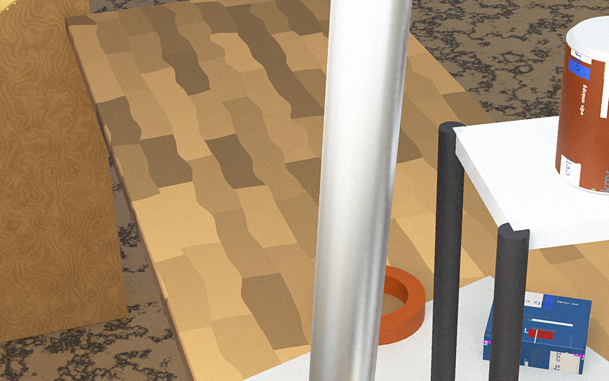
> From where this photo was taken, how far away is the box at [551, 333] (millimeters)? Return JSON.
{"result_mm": 1216}
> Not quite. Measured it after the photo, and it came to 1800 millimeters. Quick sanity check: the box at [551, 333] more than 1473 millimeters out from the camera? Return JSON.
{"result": true}
